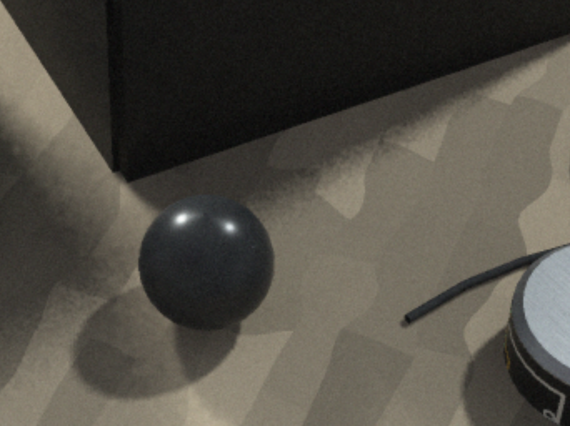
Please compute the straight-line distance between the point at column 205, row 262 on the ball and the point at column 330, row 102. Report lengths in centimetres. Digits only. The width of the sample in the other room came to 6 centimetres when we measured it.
15.8
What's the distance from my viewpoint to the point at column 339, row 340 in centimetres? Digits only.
76.7
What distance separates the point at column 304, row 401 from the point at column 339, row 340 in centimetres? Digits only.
3.7
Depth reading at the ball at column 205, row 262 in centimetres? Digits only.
72.8
